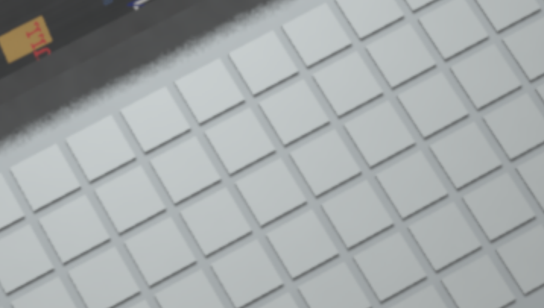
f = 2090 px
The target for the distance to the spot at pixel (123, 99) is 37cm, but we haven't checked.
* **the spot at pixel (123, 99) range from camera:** 64cm.
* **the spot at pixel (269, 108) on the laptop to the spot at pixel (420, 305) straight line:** 8cm.
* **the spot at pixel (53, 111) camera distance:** 64cm.
